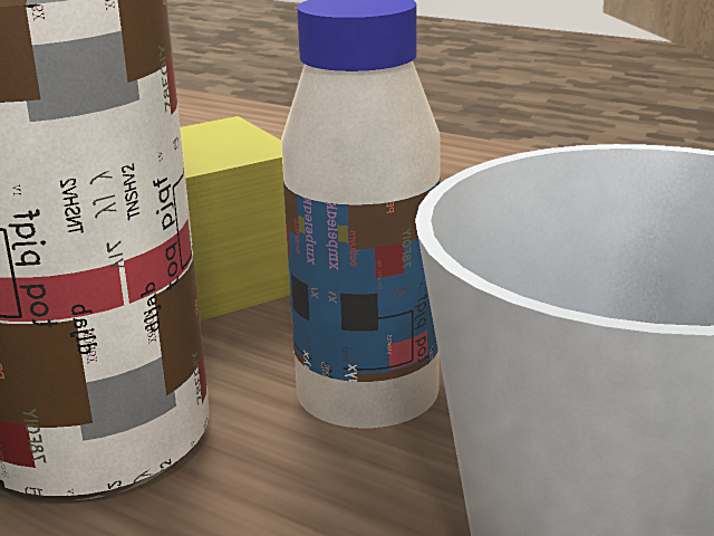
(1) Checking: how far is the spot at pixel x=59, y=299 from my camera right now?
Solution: 23.8 cm
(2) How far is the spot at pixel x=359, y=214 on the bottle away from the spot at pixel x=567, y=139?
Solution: 317 cm
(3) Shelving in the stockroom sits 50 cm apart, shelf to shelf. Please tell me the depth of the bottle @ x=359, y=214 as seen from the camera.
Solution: 26.6 cm
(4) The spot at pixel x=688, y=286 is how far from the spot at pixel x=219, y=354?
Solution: 15.2 cm
